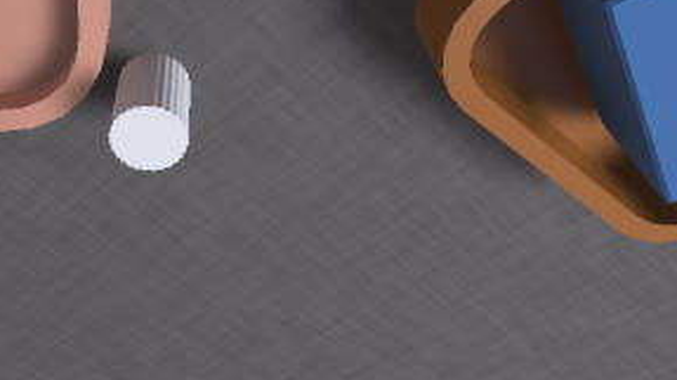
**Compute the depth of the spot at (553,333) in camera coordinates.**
290 millimeters.

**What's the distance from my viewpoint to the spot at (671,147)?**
185 millimeters.

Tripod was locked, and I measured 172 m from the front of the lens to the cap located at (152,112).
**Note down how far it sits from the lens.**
I think there's been a mix-up: it looks like 172 millimeters, not 172 m.

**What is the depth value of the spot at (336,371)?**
290 millimeters.

